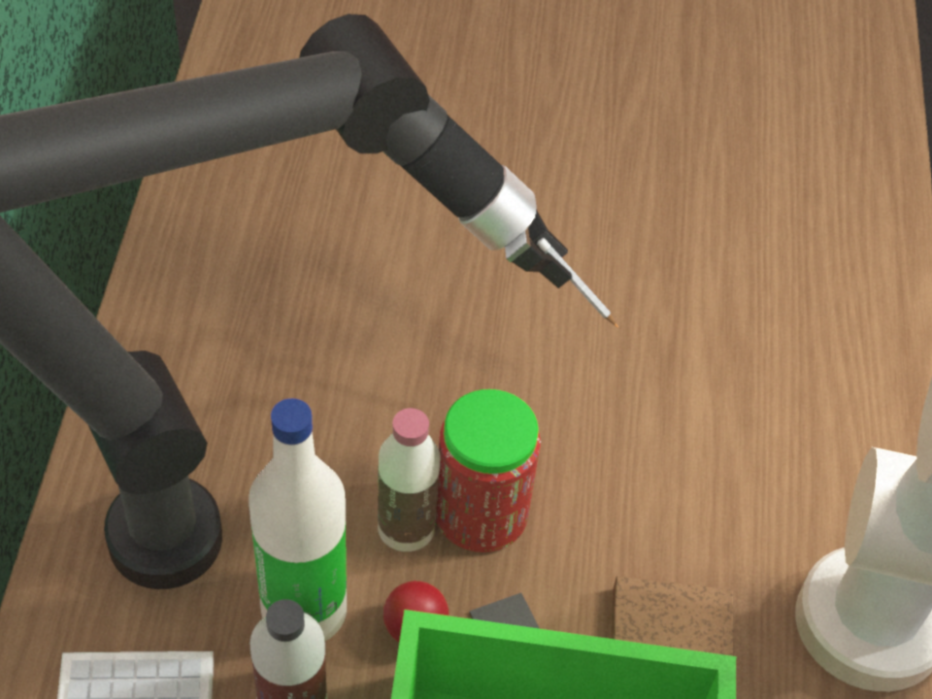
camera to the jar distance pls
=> Estimated at 50 inches.
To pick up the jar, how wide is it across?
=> roughly 3.2 inches
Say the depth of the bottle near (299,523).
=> I'd estimate 46 inches.
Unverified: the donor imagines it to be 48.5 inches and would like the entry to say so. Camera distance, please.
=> The camera is 46 inches from the bottle near (299,523).
